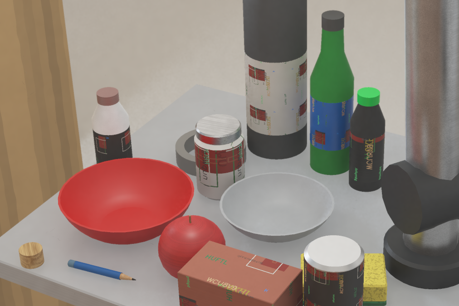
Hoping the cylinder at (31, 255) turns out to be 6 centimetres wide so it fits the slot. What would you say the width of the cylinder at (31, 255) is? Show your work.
Depth ≈ 141.2 cm
Edge pixels: (19, 257), (42, 253)
Span in pixels = √((42 - 19)² + (257 - 253)²) = 23 px
Focal length ≈ 1130 px
Real span = depth × span in pixels / focal length = 141.2 × 23 / 1130 = 2.9 cm
